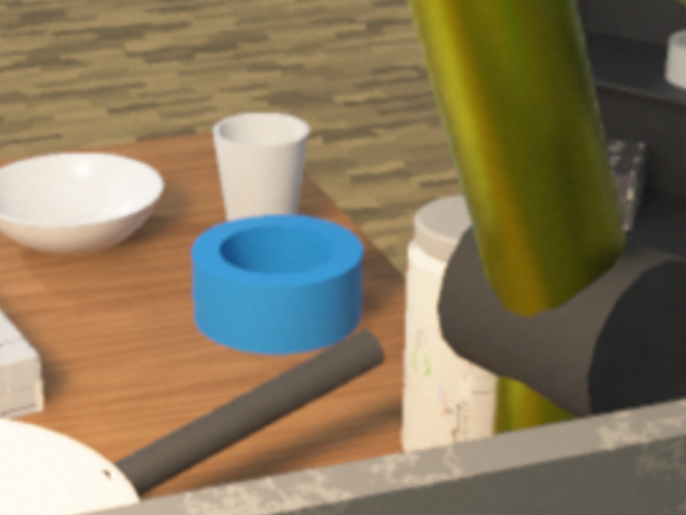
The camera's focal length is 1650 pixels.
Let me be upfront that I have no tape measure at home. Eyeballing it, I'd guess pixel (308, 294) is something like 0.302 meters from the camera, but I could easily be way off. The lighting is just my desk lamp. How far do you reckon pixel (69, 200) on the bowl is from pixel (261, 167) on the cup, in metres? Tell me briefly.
Roughly 0.17 meters.
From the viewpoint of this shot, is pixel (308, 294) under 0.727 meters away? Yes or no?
No
